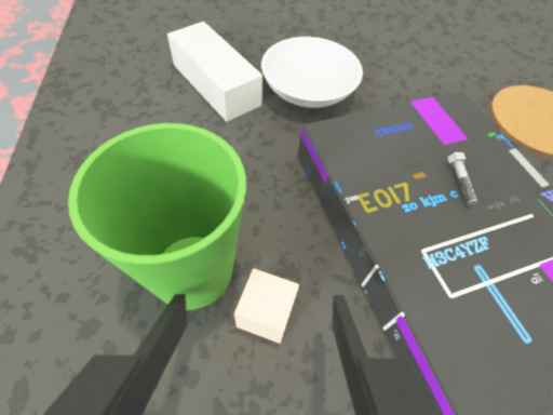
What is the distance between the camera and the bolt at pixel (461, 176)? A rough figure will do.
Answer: 9 in
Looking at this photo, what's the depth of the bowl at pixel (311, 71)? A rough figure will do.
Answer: 13 in
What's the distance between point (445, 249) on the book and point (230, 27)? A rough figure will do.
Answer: 12 in
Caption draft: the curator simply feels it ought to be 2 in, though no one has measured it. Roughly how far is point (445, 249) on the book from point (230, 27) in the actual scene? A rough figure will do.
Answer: 12 in
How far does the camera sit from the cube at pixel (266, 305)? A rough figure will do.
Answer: 7 in
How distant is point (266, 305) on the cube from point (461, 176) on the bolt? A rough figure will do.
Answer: 6 in
